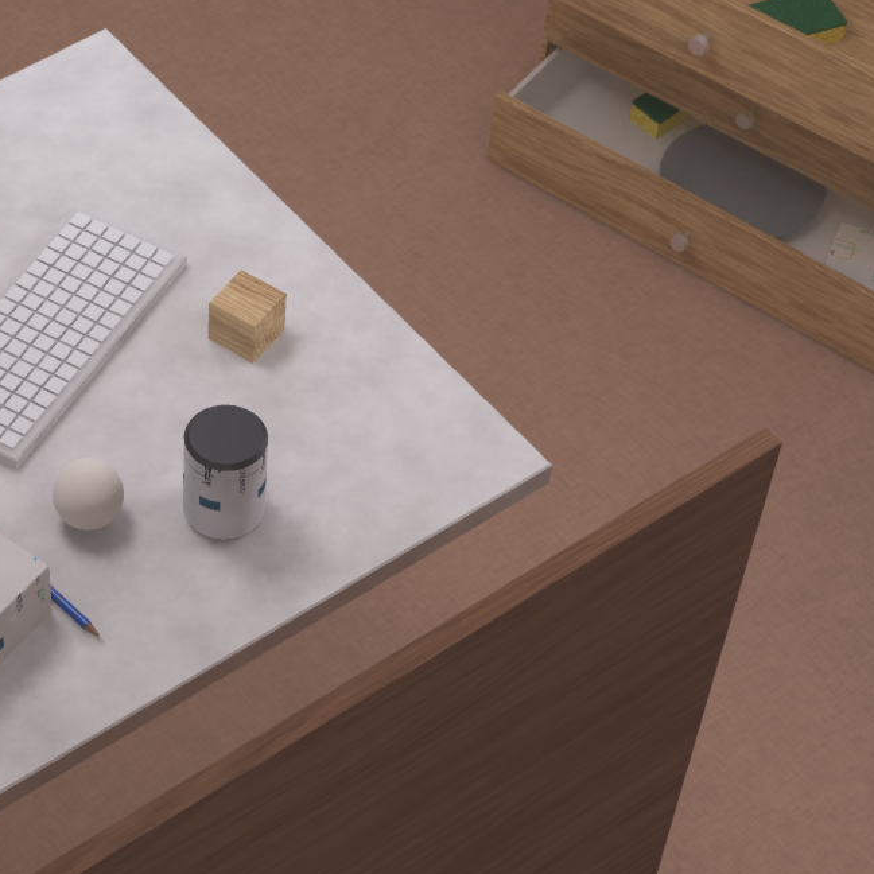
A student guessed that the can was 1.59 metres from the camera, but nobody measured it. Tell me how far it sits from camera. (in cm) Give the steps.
True span ≈ 12.4 cm
Opposite edges: (225, 406), (225, 539)
Span in the image = 539 - 406 = 133 px
Focal length ≈ 2720 px
Depth = focal length · true span / span in the image = 2720 · 12.4 / 133 = 253.6 cm
